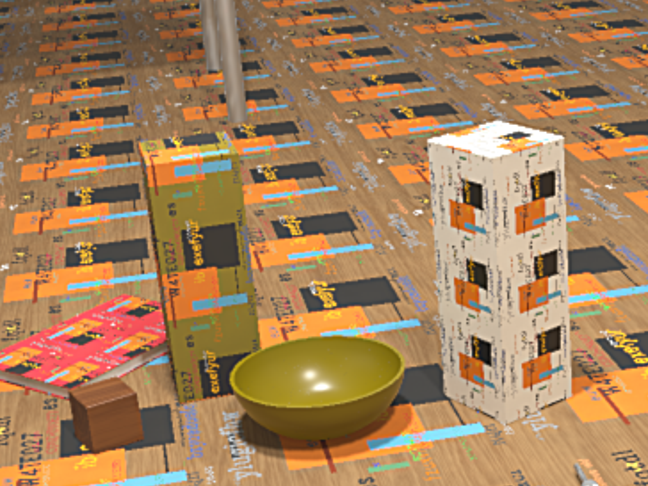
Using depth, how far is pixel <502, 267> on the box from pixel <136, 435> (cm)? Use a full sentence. From pixel <502, 267> on the box to pixel <136, 435> it is 31.3 cm.
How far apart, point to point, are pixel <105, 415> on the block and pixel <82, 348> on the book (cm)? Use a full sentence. Measured point to point, pixel <105, 415> on the block and pixel <82, 348> on the book are 19 cm apart.
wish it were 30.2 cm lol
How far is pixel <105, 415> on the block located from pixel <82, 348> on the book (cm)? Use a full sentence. The Euclidean distance from pixel <105, 415> on the block to pixel <82, 348> on the book measures 19 cm.
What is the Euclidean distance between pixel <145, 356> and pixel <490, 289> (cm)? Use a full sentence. The 3D distance between pixel <145, 356> and pixel <490, 289> comes to 35.3 cm.
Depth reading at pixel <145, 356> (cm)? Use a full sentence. Pixel <145, 356> has a depth from the camera of 126.5 cm.
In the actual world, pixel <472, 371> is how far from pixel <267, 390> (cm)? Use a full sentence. The direct distance between pixel <472, 371> and pixel <267, 390> works out to 16.5 cm.
